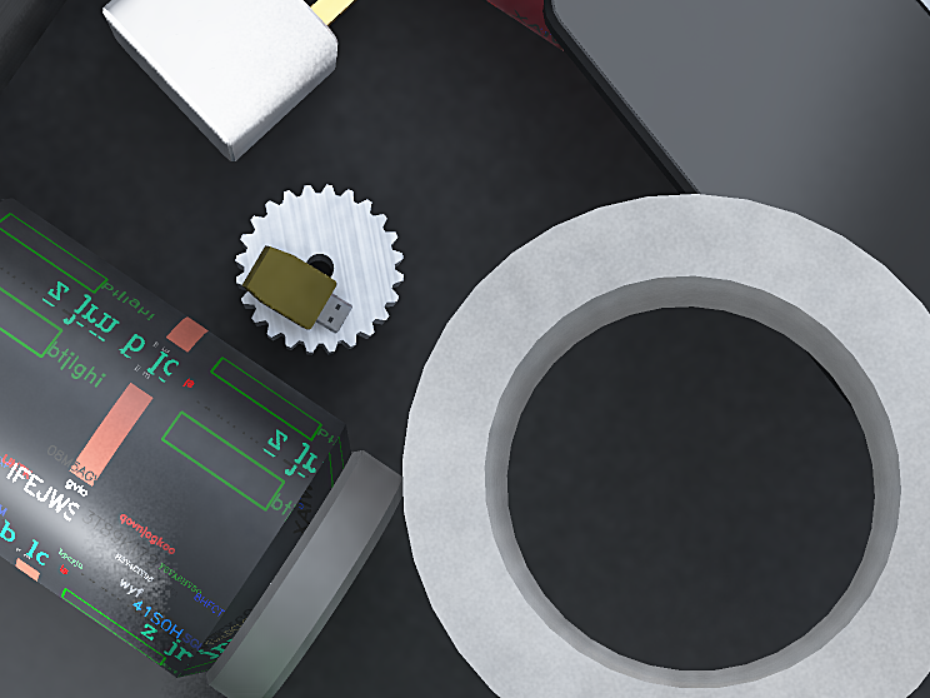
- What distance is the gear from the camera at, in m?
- Looks like 0.468m.
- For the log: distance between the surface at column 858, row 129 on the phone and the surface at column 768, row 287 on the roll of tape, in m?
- I get 0.071m.
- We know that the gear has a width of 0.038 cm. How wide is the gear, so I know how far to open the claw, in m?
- I think there's been a mix-up: it looks like 0.038m, not 0.038 cm.
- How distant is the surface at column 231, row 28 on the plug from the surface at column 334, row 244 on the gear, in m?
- Just about 0.061m.
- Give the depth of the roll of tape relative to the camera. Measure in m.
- The camera is 0.352m from the roll of tape.
